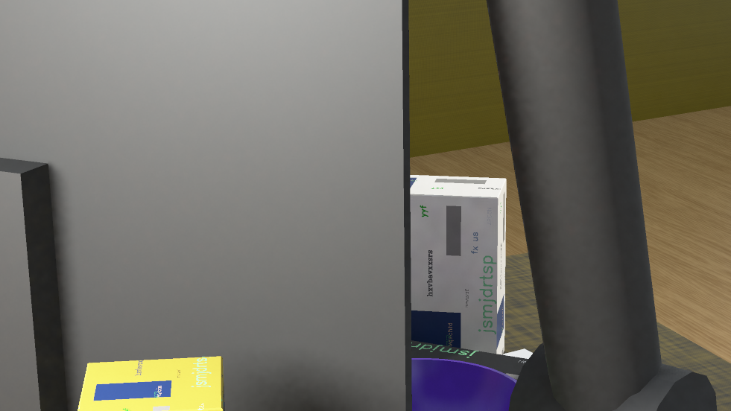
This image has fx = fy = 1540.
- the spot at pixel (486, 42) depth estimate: 5.37 metres.
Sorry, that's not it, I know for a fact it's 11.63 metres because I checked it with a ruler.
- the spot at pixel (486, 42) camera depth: 11.63 metres.
